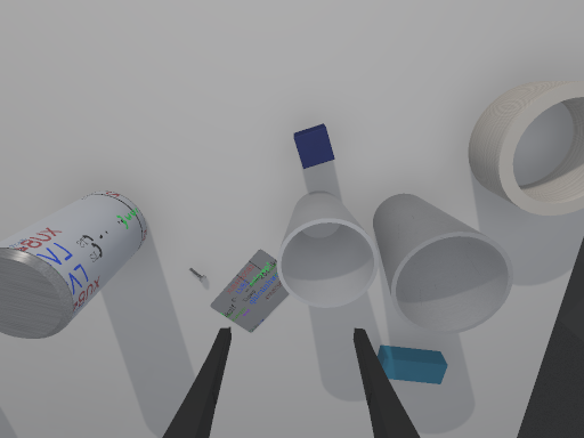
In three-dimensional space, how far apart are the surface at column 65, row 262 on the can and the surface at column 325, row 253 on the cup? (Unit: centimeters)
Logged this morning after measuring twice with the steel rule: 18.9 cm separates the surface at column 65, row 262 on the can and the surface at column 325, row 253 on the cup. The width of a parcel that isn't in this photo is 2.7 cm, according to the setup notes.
18.9 cm
